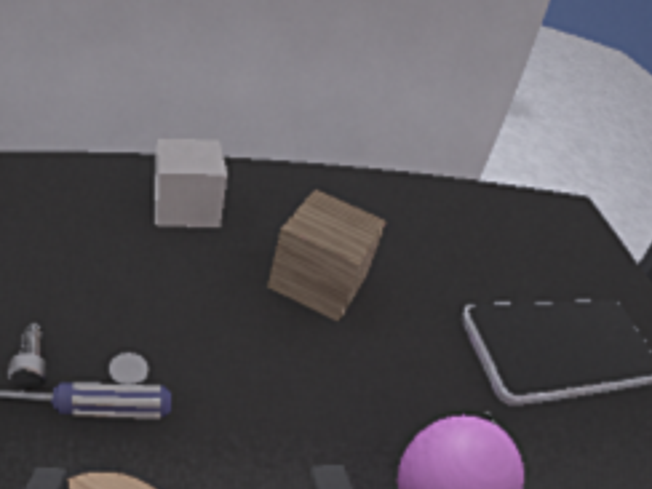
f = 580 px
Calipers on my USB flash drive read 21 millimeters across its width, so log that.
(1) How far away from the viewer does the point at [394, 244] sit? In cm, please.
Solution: 40
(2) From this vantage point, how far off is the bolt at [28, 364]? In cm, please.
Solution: 23.5
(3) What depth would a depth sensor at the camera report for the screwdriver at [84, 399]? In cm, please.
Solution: 23.5
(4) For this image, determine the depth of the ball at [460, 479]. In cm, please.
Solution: 21.1
